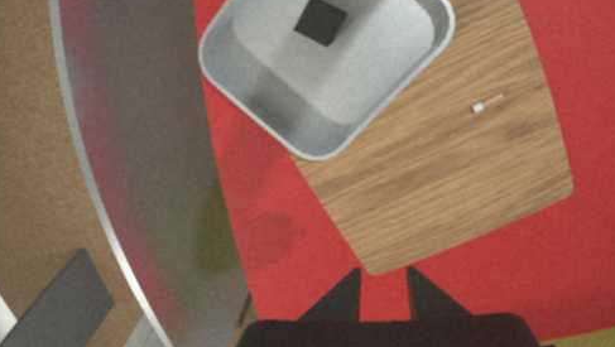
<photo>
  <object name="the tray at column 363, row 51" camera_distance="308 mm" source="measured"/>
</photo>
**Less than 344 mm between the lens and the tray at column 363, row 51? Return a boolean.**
True

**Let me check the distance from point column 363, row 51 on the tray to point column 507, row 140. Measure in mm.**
About 173 mm

